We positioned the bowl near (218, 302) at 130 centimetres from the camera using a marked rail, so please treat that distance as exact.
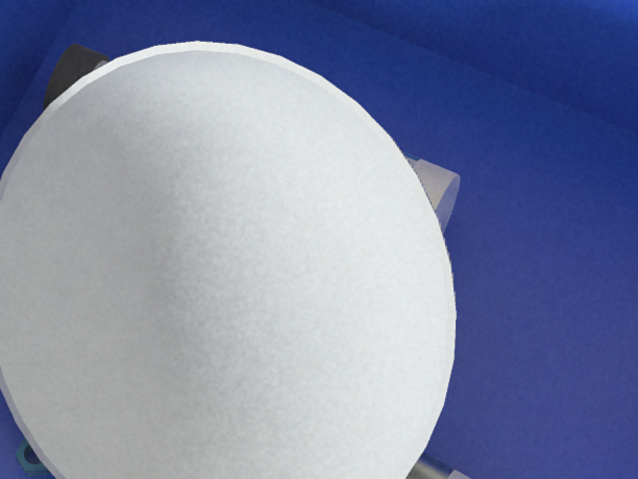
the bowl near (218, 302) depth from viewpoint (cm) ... 130
